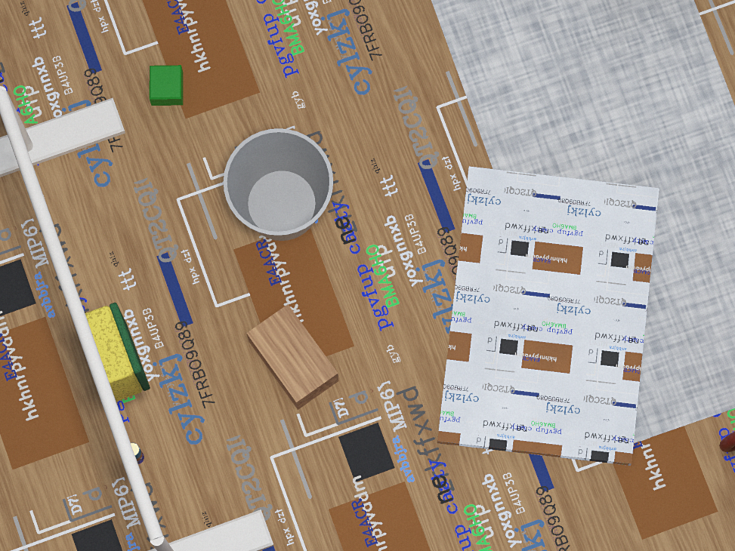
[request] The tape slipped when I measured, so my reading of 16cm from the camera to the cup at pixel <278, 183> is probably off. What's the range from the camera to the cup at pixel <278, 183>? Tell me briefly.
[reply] About 227cm from the camera.
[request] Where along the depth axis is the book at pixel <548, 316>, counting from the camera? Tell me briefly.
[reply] About 224cm.
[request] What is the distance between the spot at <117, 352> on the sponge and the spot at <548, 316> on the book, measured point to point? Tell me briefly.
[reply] Close to 37cm.
